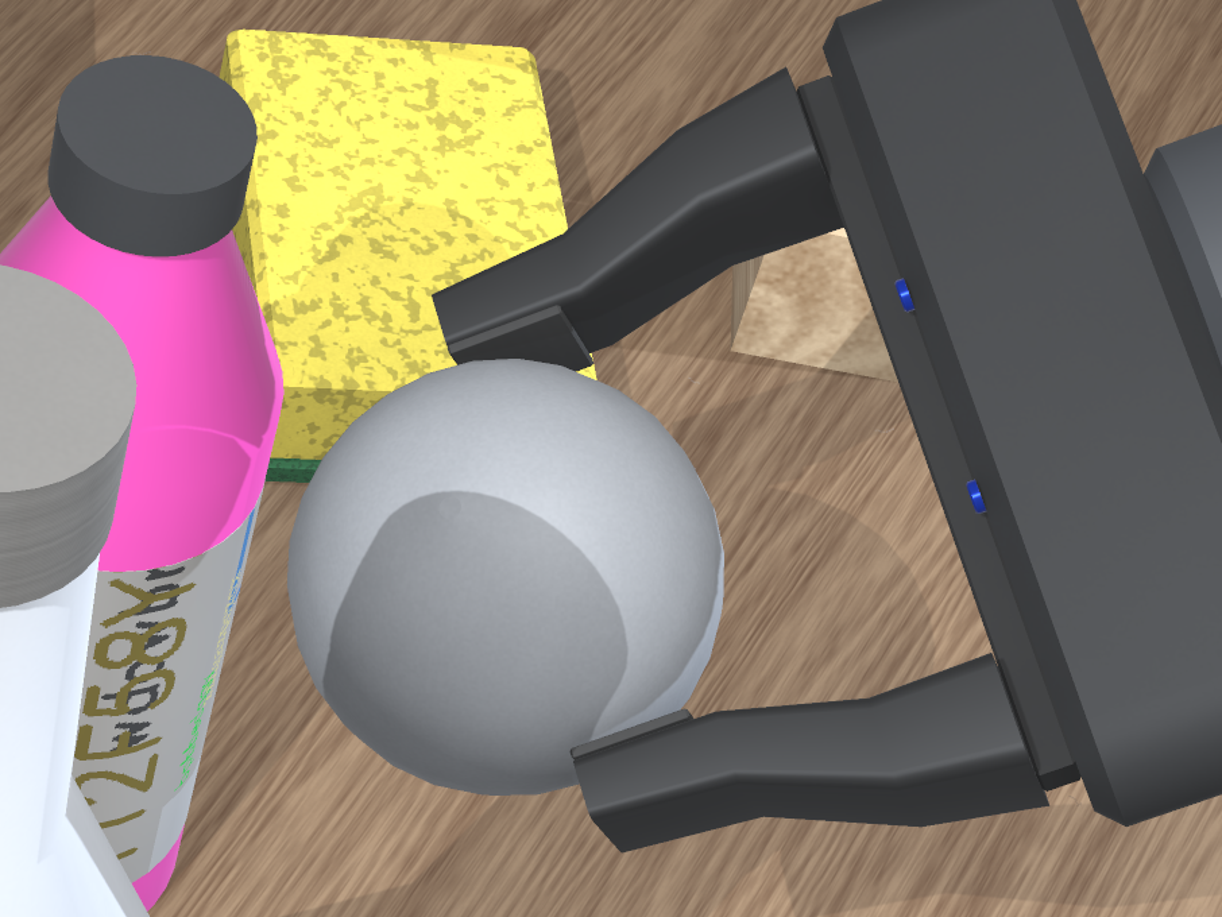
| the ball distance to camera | 22.3 in |
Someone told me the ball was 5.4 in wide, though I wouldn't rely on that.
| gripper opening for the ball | 2.6 in |
